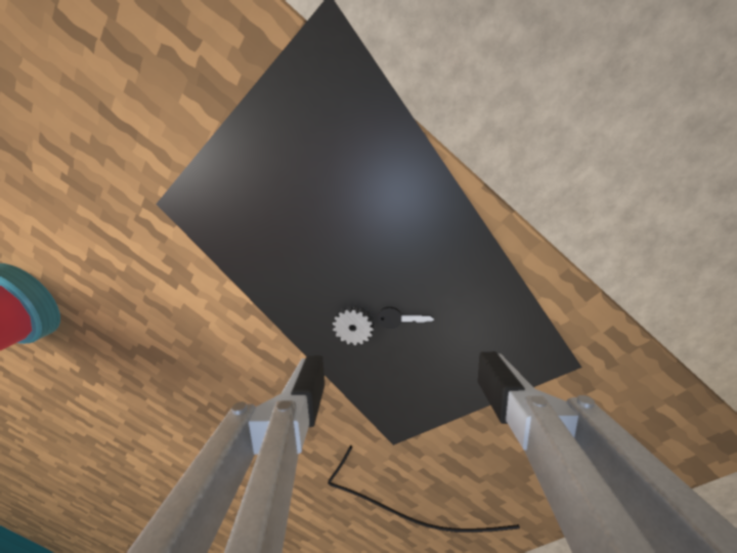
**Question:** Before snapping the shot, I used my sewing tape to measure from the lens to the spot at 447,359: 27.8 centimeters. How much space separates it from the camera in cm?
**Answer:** 27.8 cm.

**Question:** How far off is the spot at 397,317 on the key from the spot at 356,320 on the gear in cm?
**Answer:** 3.7 cm.

